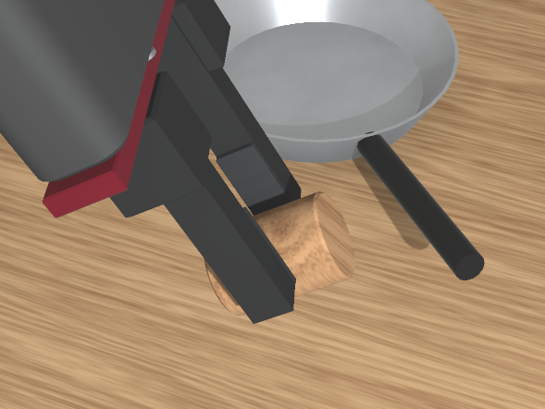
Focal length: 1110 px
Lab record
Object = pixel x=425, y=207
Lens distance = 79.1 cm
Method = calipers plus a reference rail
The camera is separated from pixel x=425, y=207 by 79.1 cm.
